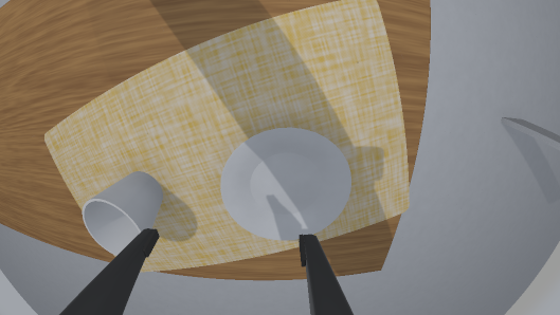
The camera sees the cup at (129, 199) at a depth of 22.3 cm.
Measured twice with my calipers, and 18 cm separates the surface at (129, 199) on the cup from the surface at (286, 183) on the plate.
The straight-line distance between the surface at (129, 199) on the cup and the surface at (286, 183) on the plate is 18 cm.
